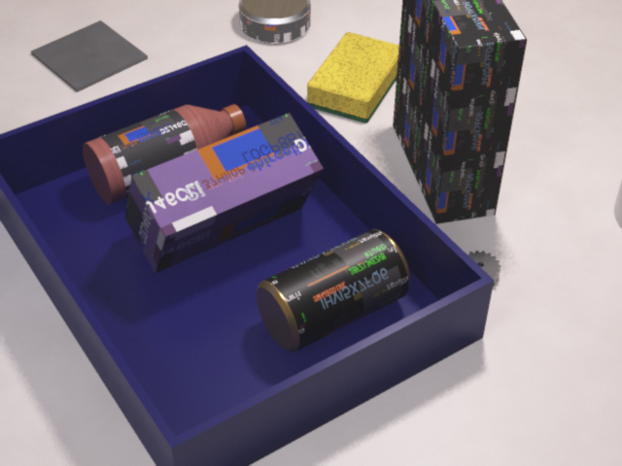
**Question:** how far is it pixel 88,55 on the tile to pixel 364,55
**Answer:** Looks like 12.5 inches.

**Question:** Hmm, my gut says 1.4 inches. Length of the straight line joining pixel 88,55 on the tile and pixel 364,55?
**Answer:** My estimate is 12.5 inches.

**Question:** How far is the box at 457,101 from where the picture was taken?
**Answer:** The box at 457,101 sits about 36 inches away.

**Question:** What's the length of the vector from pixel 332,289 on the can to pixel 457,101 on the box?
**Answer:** Close to 7.9 inches.

